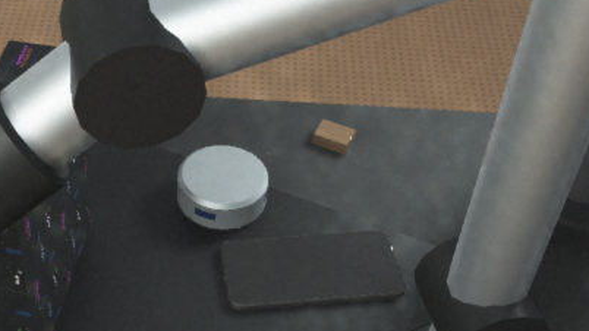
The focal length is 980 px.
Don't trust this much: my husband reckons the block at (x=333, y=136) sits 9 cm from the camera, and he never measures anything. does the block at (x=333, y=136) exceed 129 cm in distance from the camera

nope

